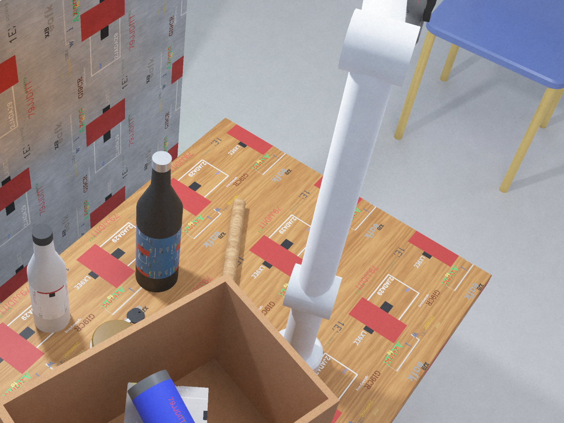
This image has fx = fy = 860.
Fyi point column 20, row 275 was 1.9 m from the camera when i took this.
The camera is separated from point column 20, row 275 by 1.9 m.
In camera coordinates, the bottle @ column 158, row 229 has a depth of 1.53 m.
